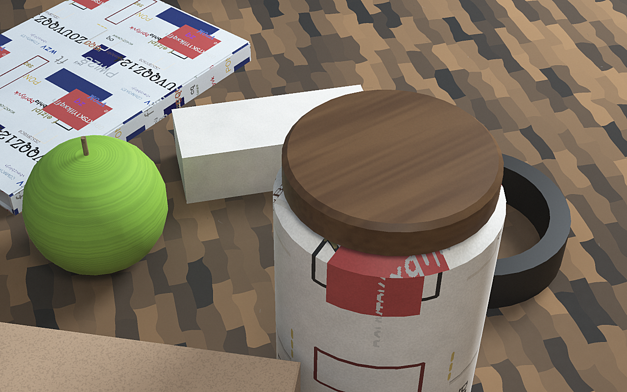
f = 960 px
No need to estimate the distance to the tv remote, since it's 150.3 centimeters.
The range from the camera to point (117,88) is 58.5 centimeters.
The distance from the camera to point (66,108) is 56.9 centimeters.
